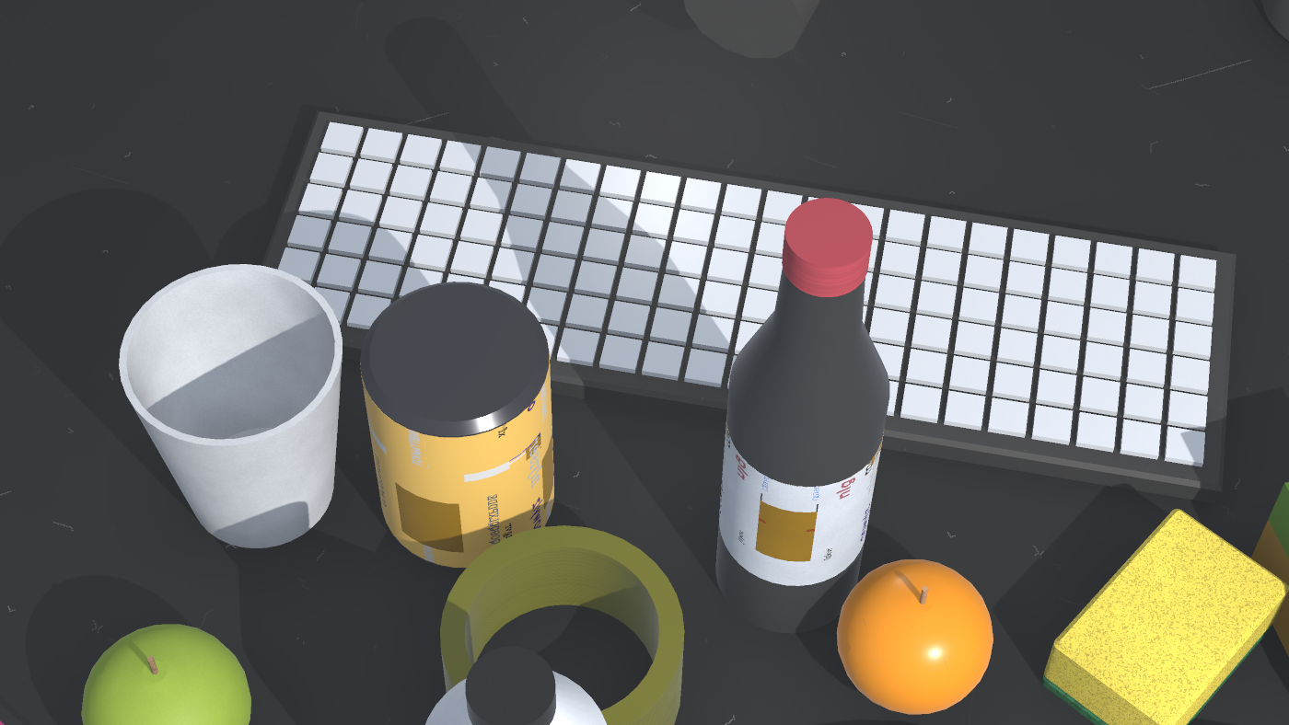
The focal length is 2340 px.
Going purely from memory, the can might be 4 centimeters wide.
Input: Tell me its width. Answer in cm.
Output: 7.2 cm
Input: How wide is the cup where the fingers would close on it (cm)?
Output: 8.3 cm
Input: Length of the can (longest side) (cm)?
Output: 11.6 cm
